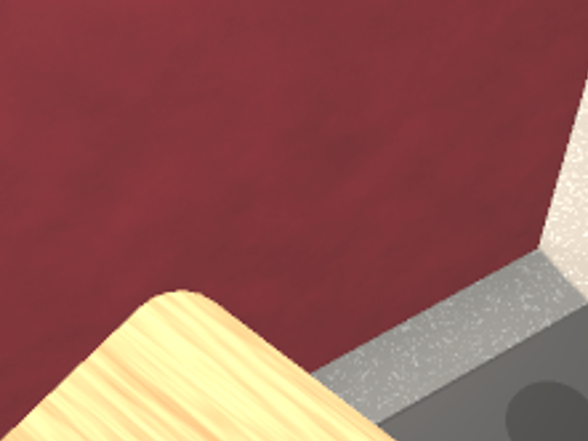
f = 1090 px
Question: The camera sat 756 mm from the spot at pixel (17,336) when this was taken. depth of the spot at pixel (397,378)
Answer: 1068 mm.

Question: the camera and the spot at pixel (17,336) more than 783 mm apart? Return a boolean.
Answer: False

